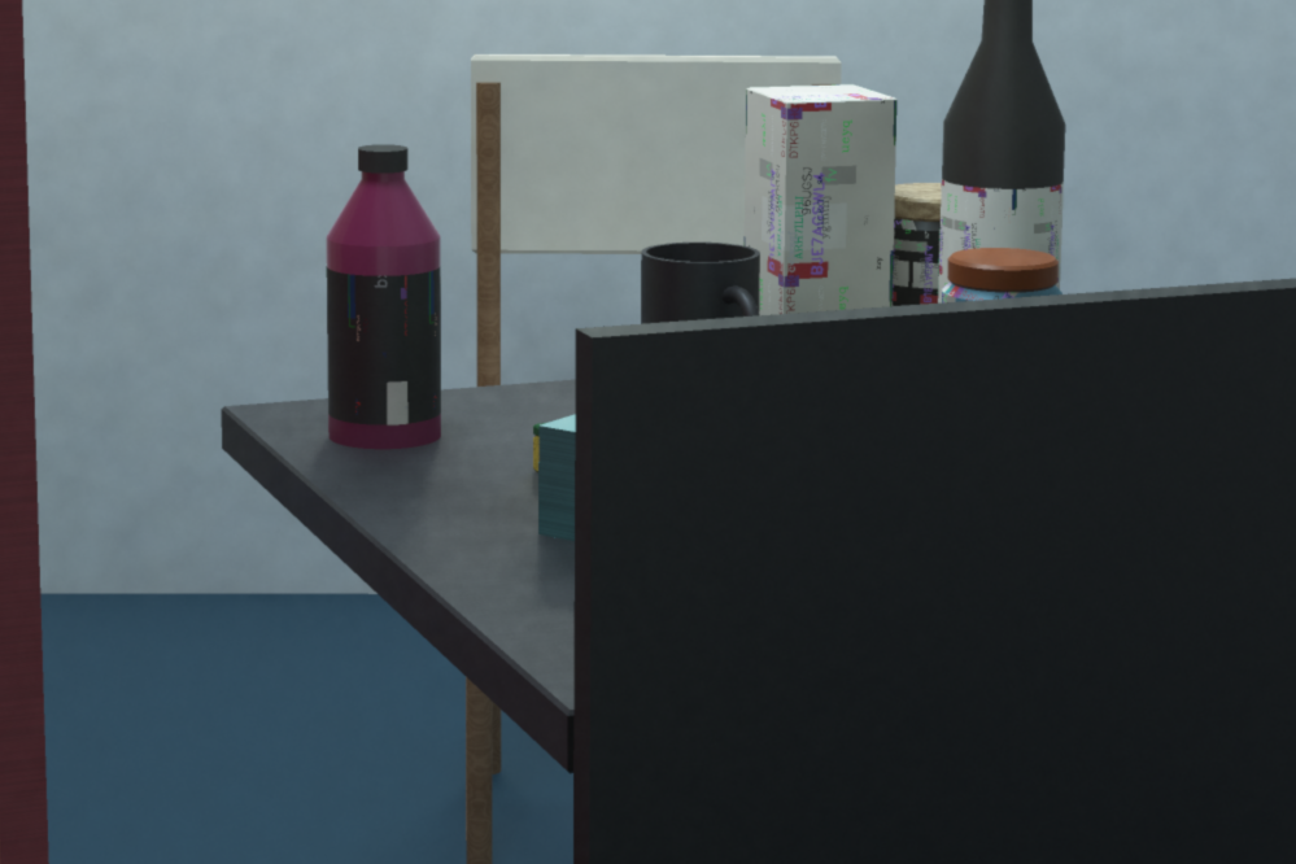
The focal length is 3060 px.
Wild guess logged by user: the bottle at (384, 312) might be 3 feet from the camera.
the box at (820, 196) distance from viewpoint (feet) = 6
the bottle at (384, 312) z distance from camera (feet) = 6
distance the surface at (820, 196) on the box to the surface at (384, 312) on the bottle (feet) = 1
